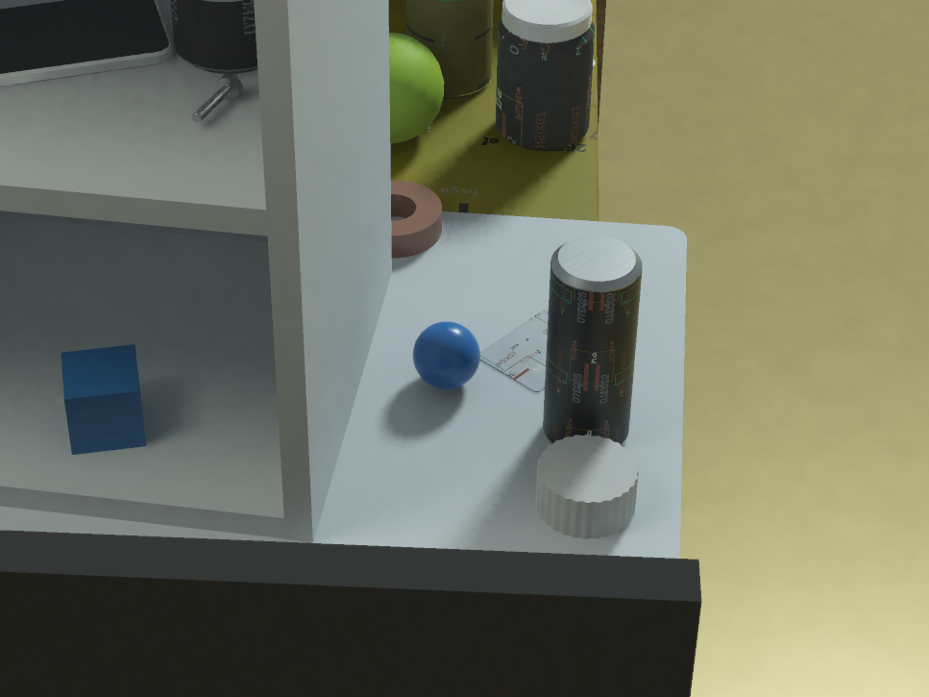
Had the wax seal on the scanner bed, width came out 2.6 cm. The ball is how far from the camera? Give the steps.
Real size ~ 4.1 cm
Opposite edges: (413, 355), (479, 355)
Size in the image = 479 - 413 = 66 px
Focal length ~ 2040 px
Distance from the camera = focal length * real size / size in the image = 2040 * 4.1 / 66 = 126.7 cm
